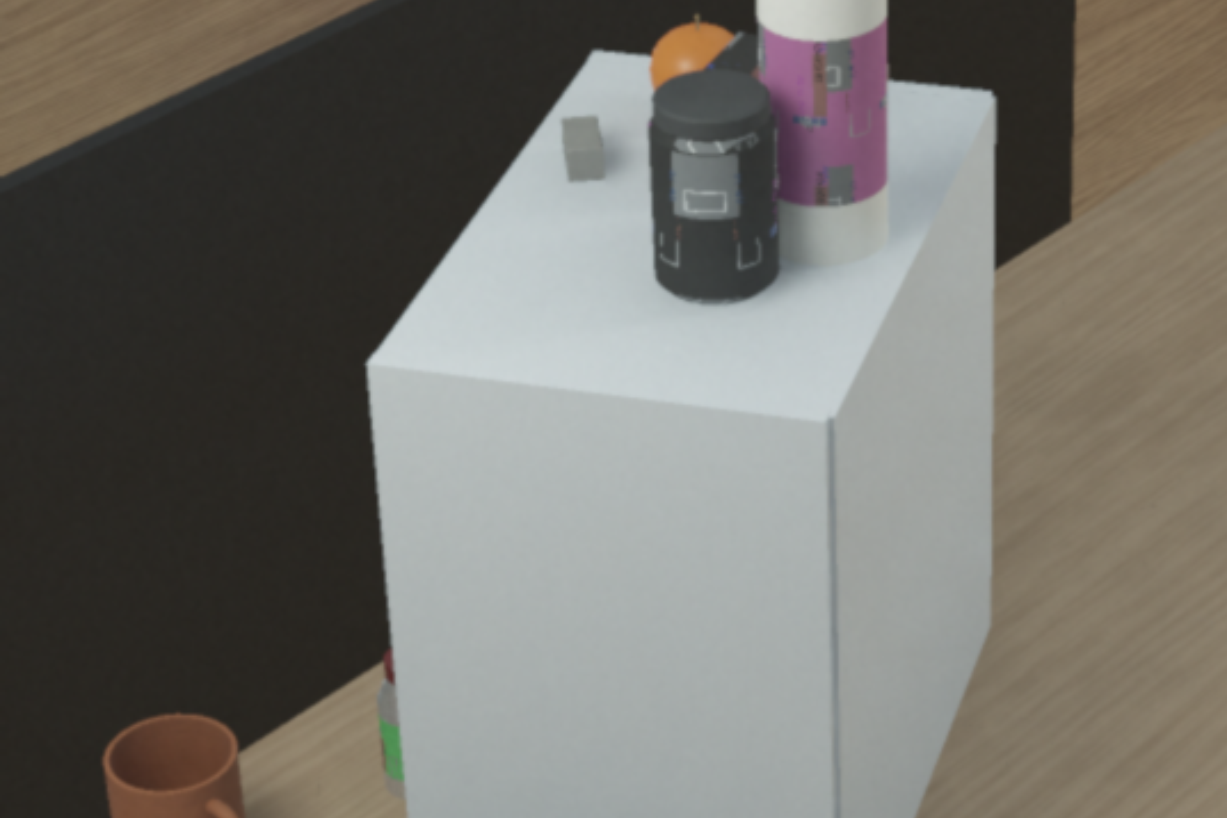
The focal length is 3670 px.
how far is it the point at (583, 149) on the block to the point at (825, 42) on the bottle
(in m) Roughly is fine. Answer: 0.2m.
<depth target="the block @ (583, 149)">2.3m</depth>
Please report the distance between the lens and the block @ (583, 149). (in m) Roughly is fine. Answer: 2.3m.
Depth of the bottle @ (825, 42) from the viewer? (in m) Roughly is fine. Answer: 2.1m.
